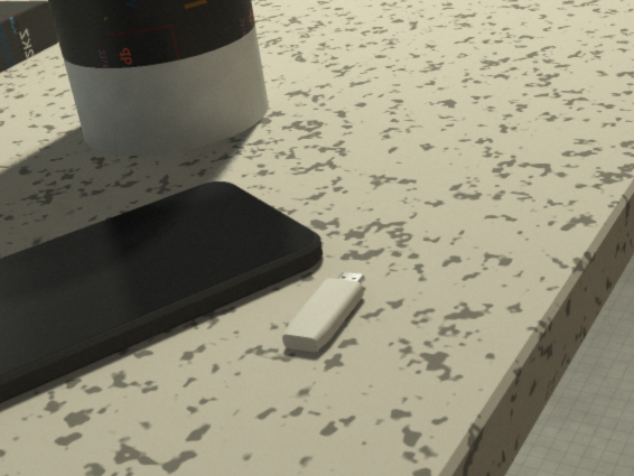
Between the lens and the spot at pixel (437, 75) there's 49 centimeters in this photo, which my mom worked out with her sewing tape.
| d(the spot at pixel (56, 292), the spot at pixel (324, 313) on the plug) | 9 centimeters |
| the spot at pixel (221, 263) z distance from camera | 33 centimeters |
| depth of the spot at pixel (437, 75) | 49 centimeters |
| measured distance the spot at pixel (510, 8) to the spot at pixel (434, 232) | 27 centimeters |
